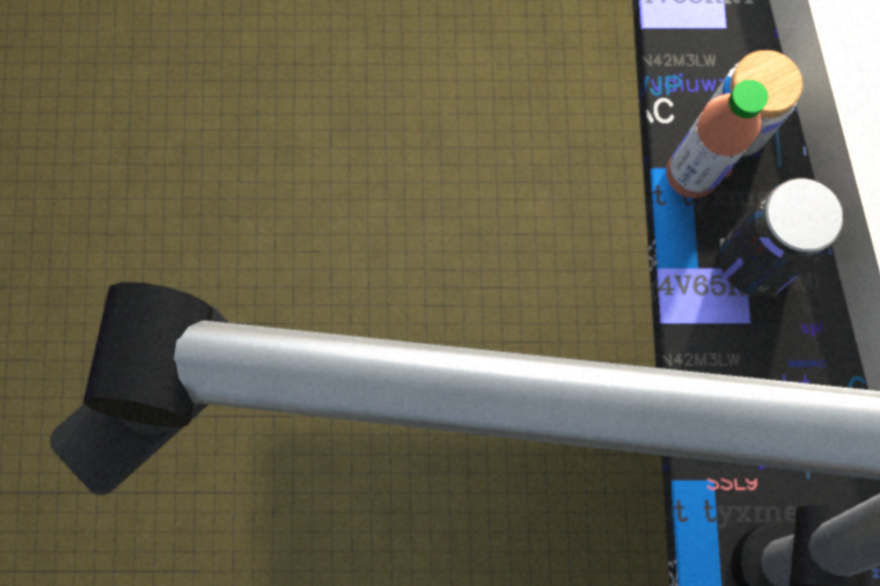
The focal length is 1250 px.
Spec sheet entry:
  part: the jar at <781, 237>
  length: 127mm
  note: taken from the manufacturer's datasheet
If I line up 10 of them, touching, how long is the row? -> 1270mm.
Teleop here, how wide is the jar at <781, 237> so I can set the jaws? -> 69mm.
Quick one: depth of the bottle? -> 1096mm.
